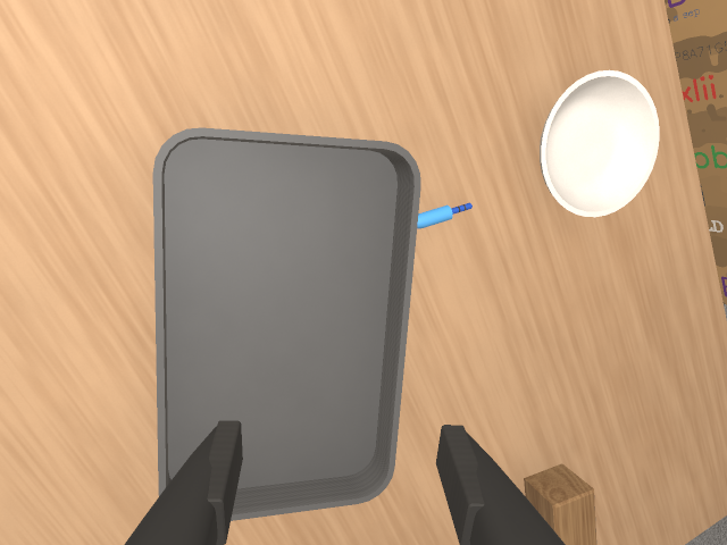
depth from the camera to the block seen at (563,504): 309 mm
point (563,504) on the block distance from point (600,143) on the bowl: 220 mm
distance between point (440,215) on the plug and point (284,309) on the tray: 98 mm
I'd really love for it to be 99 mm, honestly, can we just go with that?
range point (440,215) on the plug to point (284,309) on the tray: 98 mm
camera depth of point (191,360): 238 mm
